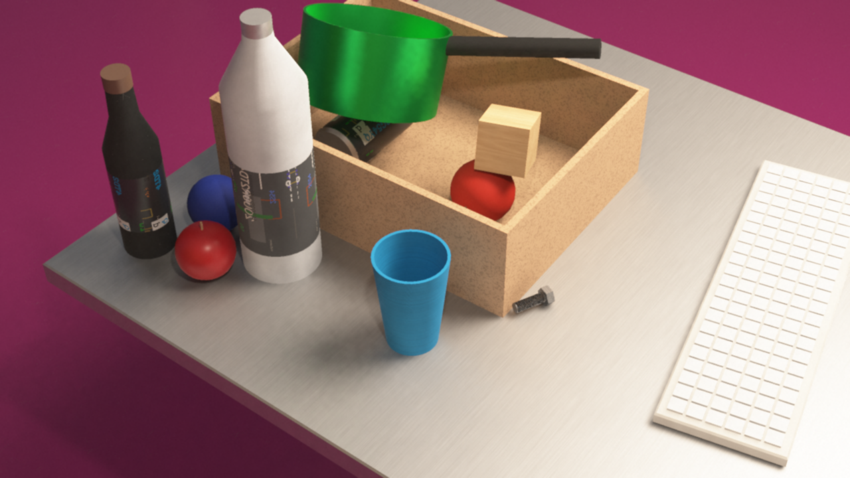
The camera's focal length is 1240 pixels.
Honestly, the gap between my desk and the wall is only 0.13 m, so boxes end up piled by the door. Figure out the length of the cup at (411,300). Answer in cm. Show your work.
Distance: about 125.8 cm
Edges: (411, 230), (411, 355)
Size in pixels = 355 - 230 = 125 px
Physical size = distance * size in pixels / focal length = 125.8 * 125 / 1240 = 12.7 cm
